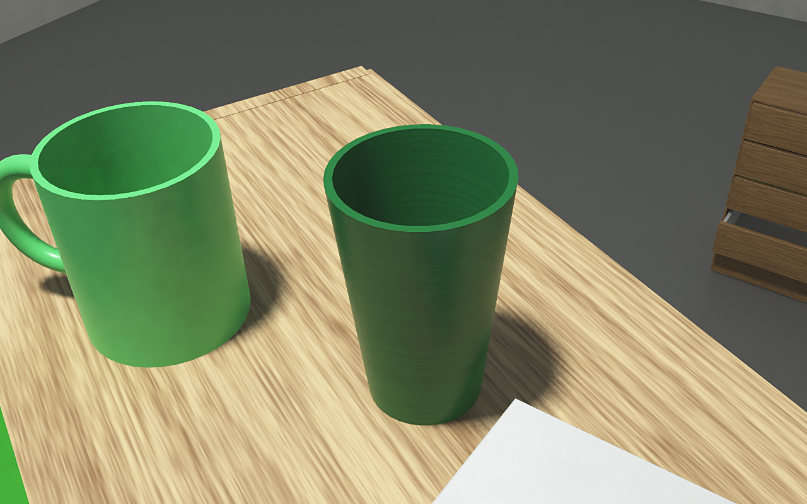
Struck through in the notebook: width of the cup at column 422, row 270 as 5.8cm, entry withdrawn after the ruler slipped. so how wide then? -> 5.6cm
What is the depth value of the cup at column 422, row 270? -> 27.9cm
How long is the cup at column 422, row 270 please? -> 11.1cm
